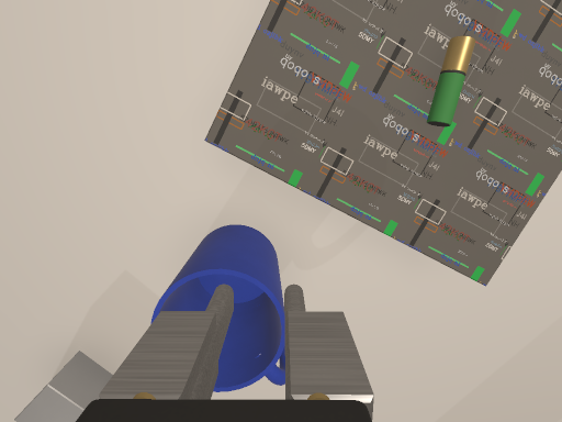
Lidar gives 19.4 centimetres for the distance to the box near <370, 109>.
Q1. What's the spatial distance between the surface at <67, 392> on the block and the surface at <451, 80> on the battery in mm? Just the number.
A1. 361

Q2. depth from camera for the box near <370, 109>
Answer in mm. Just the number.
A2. 194

